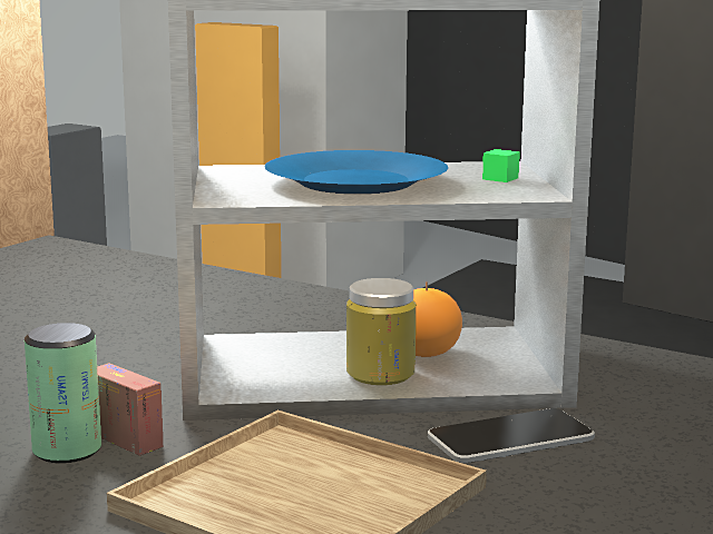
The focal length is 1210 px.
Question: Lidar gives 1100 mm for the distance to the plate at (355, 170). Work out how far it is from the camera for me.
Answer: 1100 mm

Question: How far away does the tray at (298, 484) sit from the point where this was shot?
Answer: Approximately 888 mm

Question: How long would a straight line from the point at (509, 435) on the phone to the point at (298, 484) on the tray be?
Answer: Approximately 184 mm

